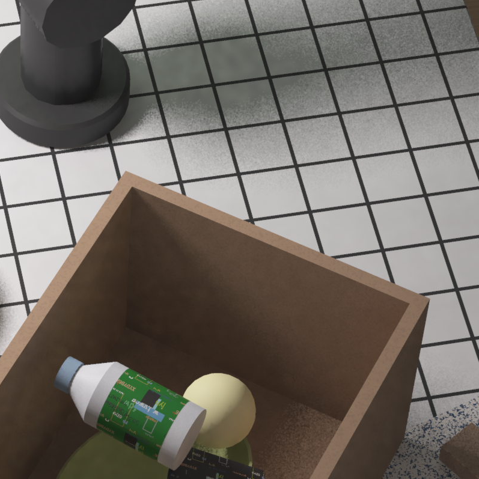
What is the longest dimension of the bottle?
approx. 0.13 meters
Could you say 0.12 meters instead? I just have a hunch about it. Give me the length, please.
approx. 0.13 meters
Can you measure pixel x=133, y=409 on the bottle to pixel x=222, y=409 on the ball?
approx. 0.09 meters
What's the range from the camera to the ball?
approx. 2.54 meters
